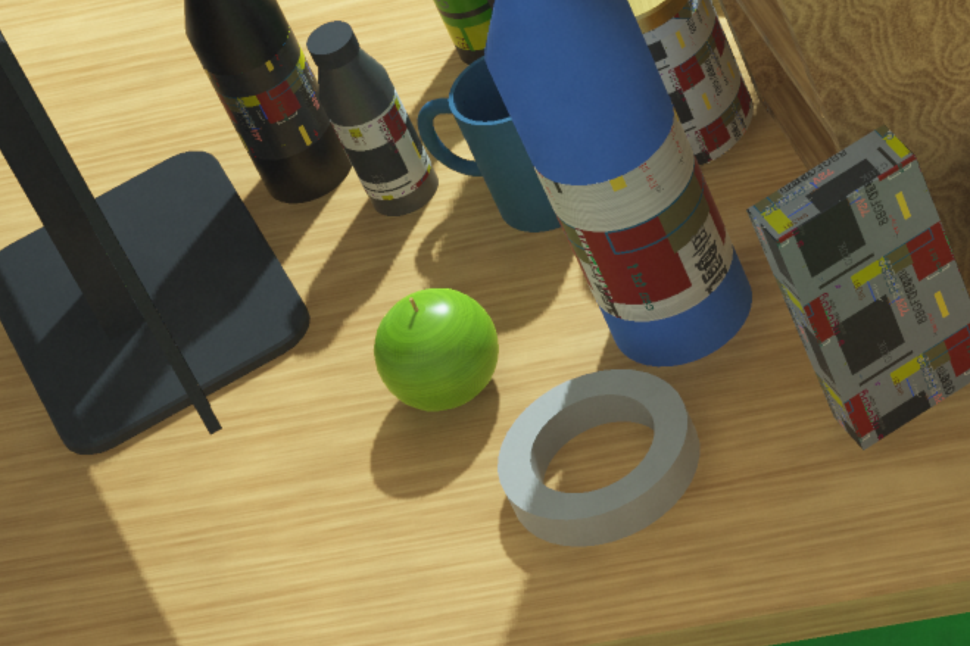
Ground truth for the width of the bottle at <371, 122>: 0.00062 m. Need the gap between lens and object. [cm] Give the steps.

0.00062 m can't be right, so I'll go by the picture.
Physical span ≈ 4.4 cm
Opposite edges: (338, 133), (401, 101)
Apparent span = √((401 - 338)² + (133 - 101)²) = 71 px
Focal length ≈ 4460 px
Distance from the camera = focal length · physical span / apparent span = 4460 · 4.4 / 71 = 276.4 cm
